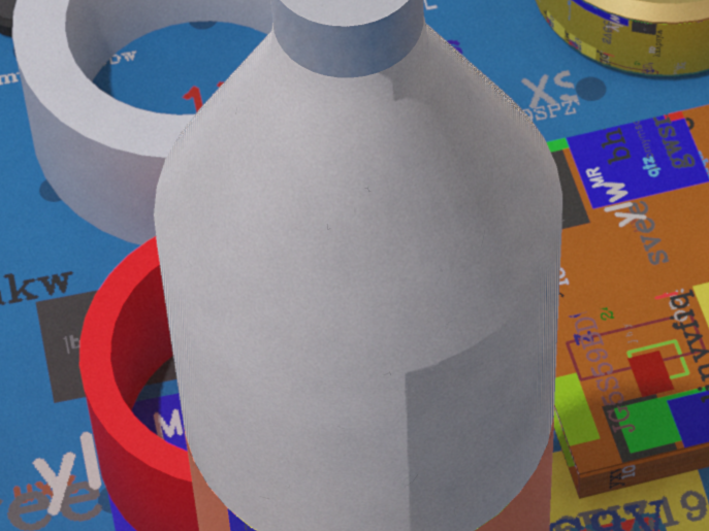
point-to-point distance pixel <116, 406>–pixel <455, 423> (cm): 21.1
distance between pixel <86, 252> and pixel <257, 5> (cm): 10.2
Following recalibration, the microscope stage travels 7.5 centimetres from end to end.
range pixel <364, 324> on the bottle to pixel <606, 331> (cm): 28.3
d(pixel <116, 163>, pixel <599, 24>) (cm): 16.1
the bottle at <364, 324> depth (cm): 61.9
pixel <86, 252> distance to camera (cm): 93
